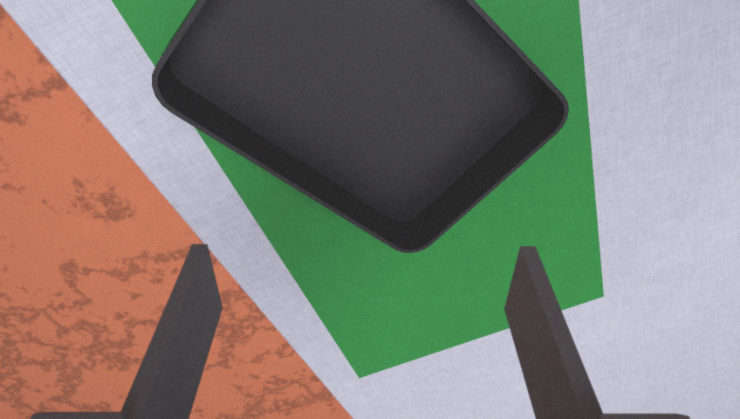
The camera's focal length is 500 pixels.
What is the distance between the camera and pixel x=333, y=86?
312 mm.
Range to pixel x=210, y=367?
1751 mm.
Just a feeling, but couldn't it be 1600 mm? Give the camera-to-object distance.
1751 mm.
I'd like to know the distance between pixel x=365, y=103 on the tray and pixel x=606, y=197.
218 mm.
